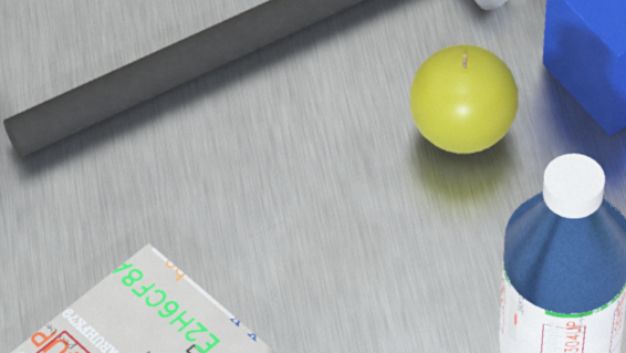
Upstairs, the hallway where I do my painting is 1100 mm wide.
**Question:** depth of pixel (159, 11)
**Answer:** 1397 mm

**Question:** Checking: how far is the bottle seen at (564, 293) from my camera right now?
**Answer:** 1110 mm

